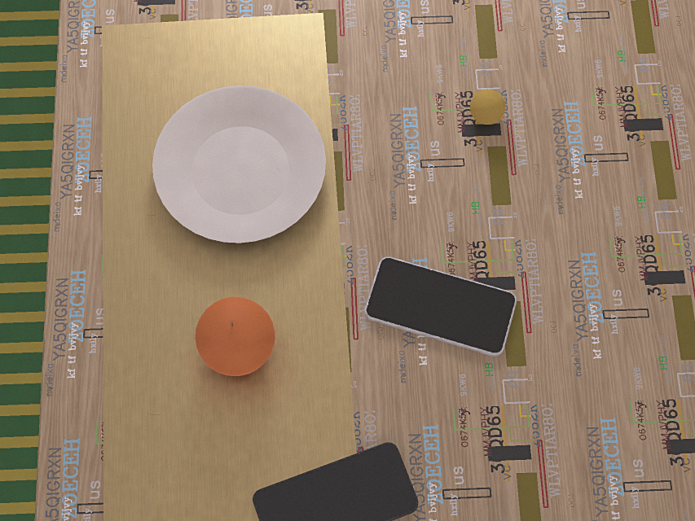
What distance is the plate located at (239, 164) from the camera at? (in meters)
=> Its depth is about 1.37m.
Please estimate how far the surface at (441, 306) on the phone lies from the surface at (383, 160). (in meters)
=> 0.19m or so.
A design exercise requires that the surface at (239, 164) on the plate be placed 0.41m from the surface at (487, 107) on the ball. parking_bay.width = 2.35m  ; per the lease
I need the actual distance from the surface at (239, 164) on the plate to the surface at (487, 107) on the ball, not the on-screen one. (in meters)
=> approx 0.28m
